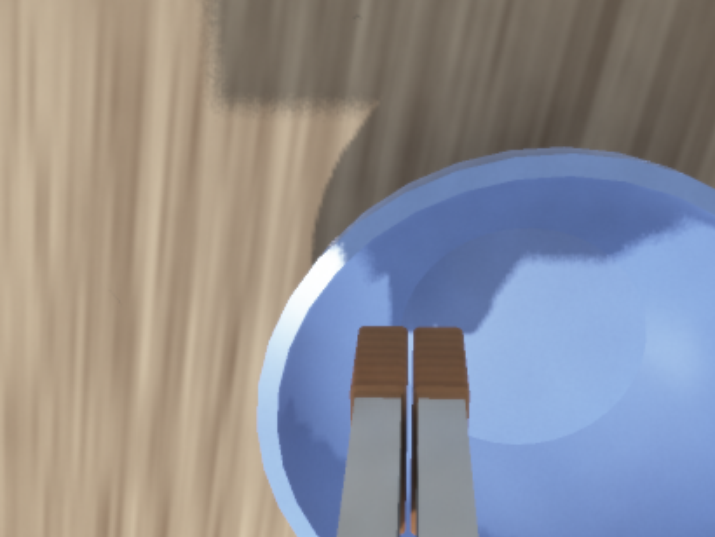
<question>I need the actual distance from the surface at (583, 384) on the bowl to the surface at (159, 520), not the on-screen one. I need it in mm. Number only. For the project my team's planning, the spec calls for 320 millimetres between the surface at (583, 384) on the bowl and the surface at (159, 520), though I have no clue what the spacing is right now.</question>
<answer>94</answer>
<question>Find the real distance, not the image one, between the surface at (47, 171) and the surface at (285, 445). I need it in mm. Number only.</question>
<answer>65</answer>
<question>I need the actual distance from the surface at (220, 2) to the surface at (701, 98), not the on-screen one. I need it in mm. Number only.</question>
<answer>81</answer>
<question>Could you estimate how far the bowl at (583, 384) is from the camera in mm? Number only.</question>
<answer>135</answer>
